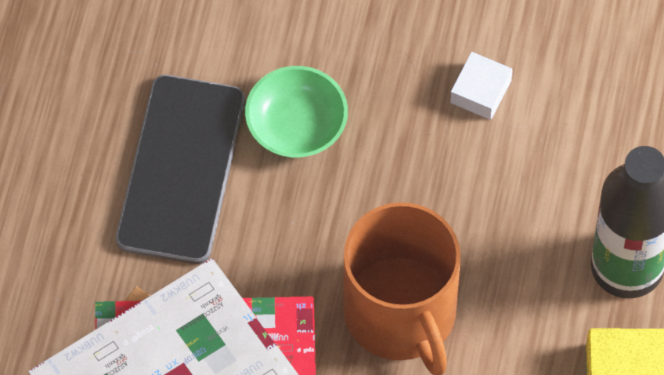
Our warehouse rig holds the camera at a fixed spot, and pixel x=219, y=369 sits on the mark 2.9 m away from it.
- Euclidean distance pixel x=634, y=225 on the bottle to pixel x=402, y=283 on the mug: 0.2 m
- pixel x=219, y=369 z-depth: 2.9 m
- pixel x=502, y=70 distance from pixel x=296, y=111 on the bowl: 0.2 m
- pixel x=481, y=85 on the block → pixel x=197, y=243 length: 0.3 m
